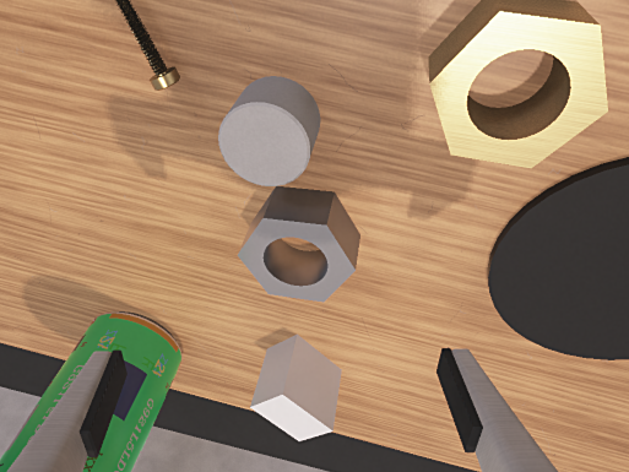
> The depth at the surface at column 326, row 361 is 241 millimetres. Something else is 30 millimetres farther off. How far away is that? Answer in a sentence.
That comes to 271 millimetres.
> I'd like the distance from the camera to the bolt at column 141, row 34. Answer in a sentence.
It's 143 millimetres away.
